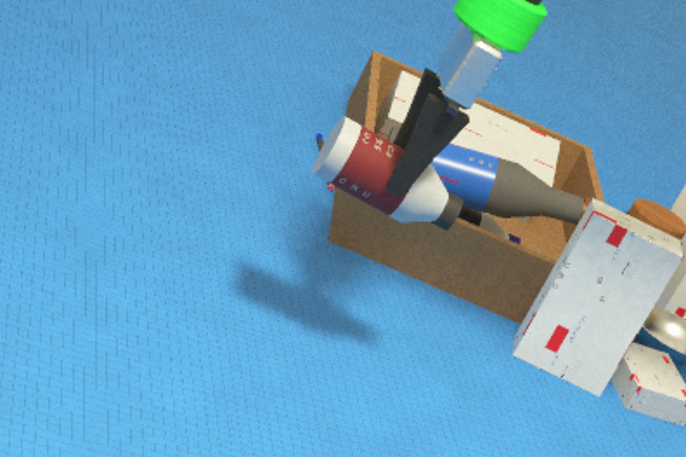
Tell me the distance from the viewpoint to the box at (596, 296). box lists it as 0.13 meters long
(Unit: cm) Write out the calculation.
True size ≈ 13.0 cm (your figure)
Endpoints: (554, 374), (640, 222)
Apparent size = √((640 - 554)² + (374 - 222)²) = 175 px
Focal length ≈ 1550 px
Distance = focal length · true size / apparent size = 1550 · 13.0 / 175 = 115.1 cm
